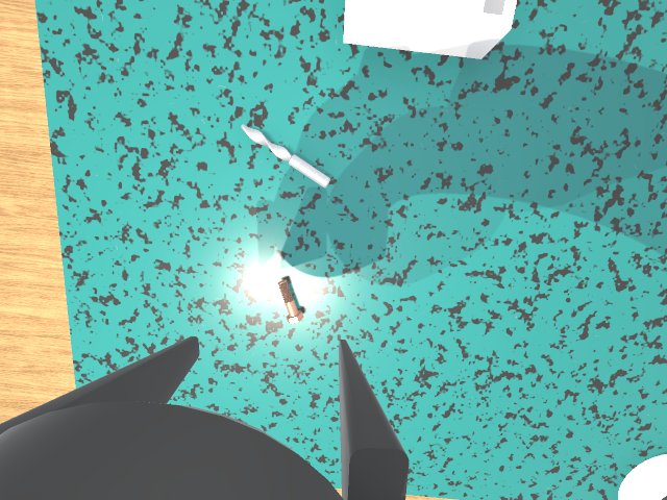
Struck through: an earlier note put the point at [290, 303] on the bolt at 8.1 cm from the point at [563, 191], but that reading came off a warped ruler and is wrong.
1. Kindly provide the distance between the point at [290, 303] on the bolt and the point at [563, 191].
23.1 cm
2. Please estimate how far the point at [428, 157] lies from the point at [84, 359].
About 34.3 cm apart.
